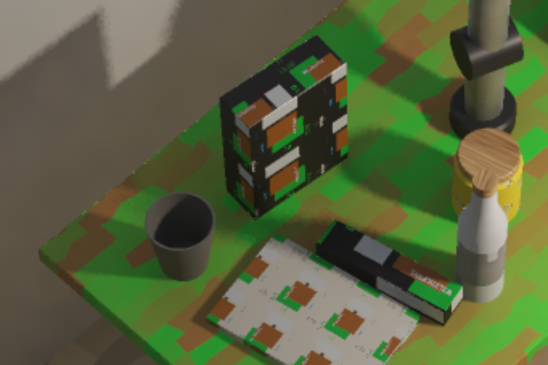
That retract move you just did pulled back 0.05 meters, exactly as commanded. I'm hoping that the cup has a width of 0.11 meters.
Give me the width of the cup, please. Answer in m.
approximately 0.08 meters
